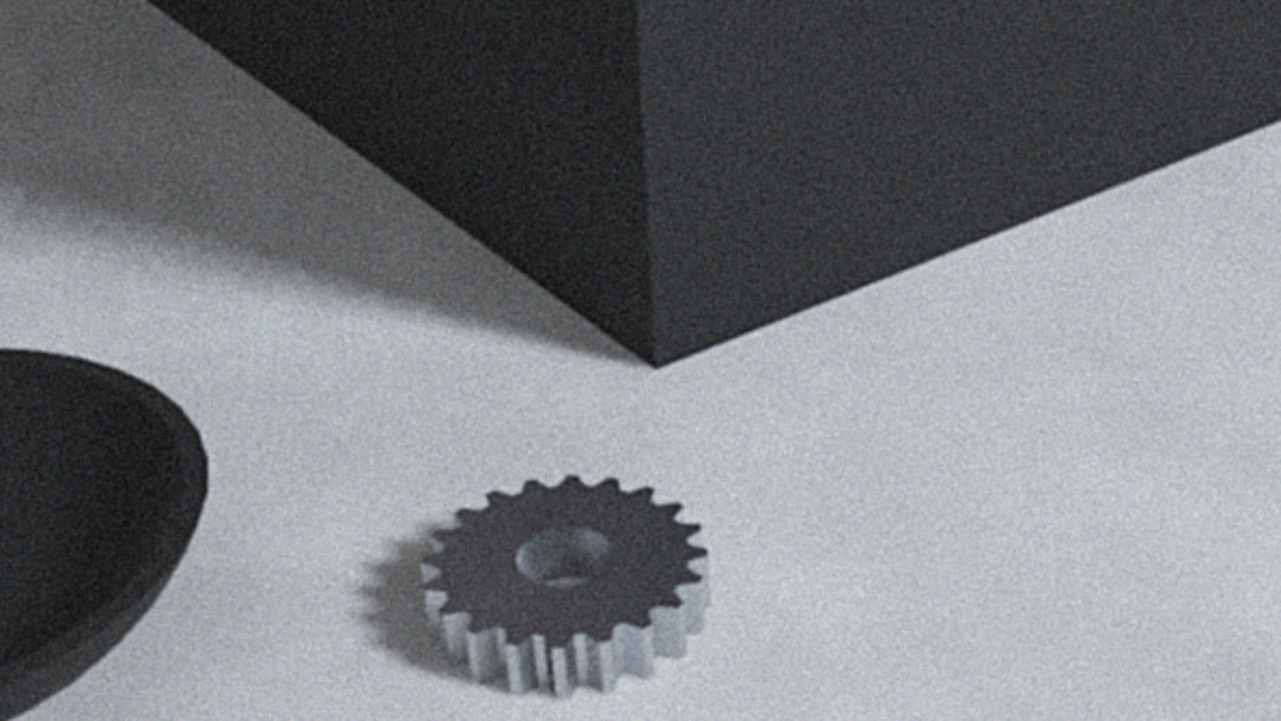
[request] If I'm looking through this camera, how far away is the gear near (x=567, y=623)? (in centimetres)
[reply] 22.5
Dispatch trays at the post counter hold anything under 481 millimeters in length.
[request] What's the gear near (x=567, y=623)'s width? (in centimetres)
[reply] 3.4
